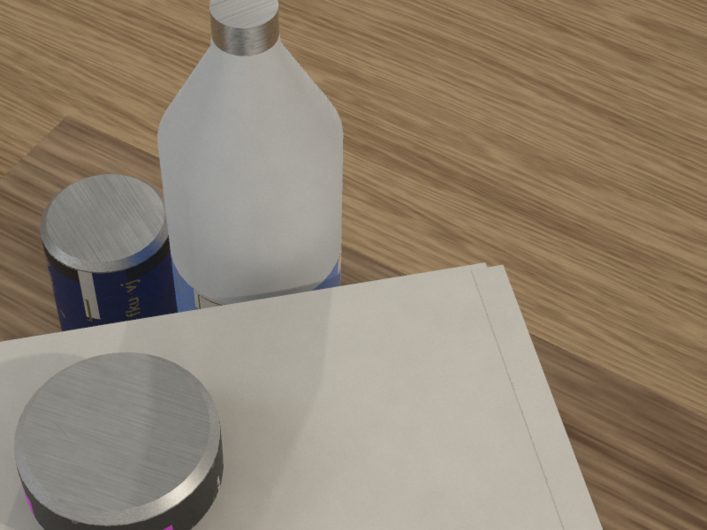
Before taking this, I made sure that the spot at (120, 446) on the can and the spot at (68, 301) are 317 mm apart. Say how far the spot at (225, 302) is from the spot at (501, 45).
1688 mm.
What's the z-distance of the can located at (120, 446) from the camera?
763 mm.
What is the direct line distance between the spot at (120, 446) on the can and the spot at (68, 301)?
317 mm.
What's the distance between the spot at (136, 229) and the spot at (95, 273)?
45 mm.
